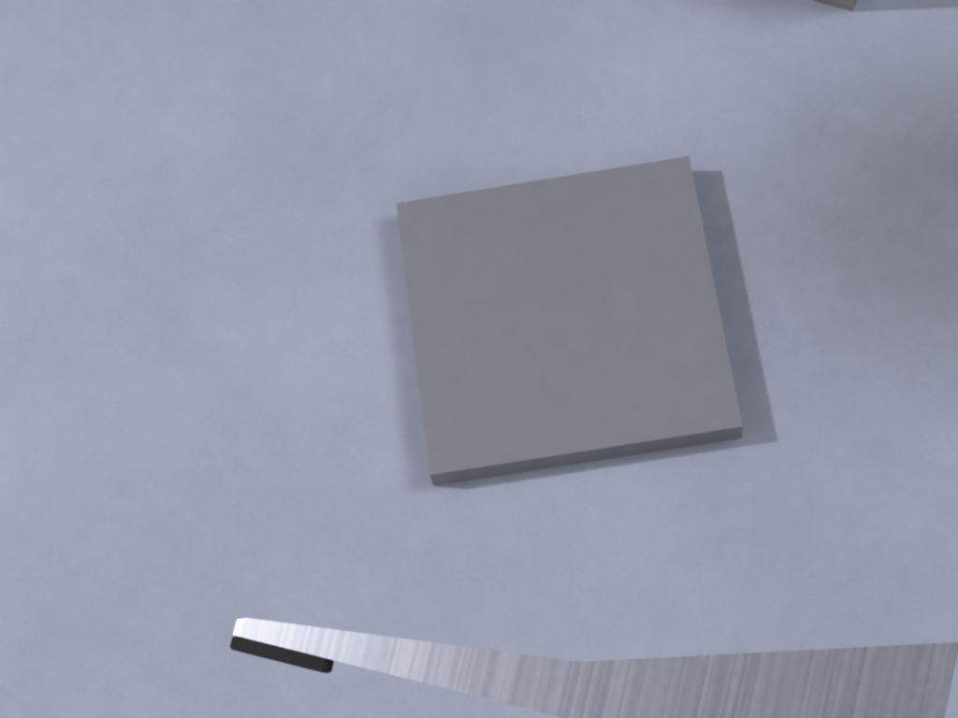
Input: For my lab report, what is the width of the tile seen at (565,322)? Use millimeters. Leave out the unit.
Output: 74
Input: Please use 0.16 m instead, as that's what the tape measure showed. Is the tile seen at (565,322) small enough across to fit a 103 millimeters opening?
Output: no
